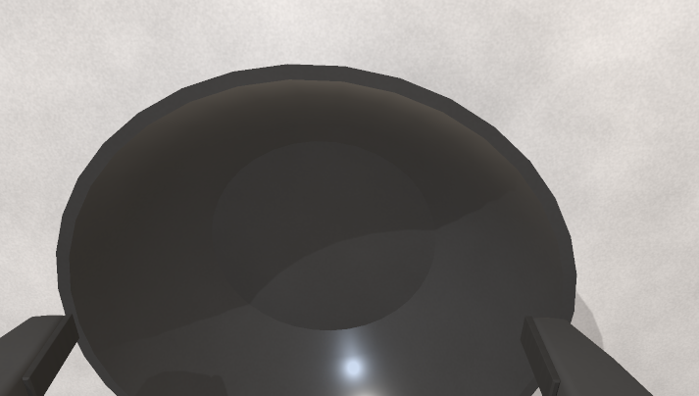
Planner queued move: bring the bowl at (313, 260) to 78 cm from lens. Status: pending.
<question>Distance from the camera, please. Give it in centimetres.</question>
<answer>16.3 cm</answer>
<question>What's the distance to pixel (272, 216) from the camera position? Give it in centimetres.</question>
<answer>15.6 cm</answer>
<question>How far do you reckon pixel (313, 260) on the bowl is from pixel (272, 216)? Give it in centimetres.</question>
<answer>1.9 cm</answer>
